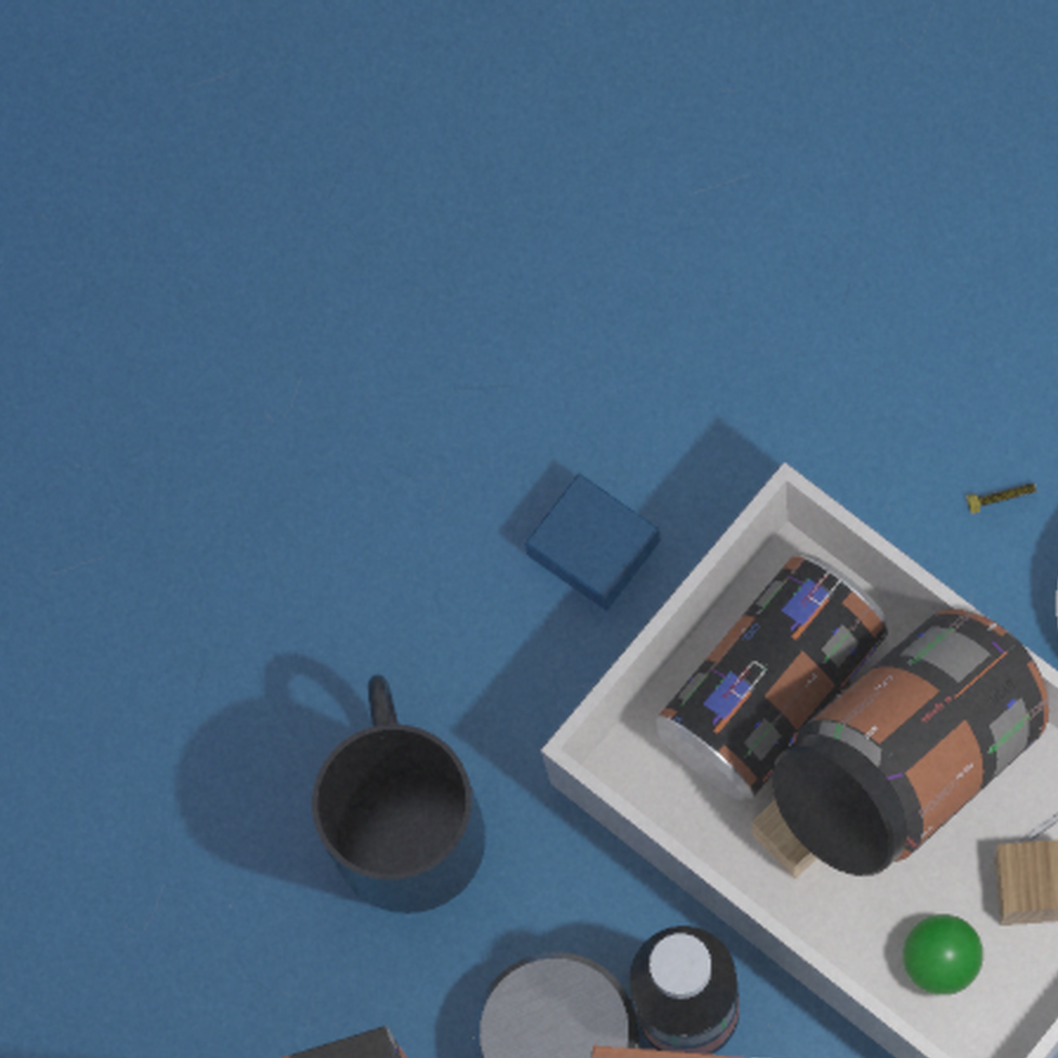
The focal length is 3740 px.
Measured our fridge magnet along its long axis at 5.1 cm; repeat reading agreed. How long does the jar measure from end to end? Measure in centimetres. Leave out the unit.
15
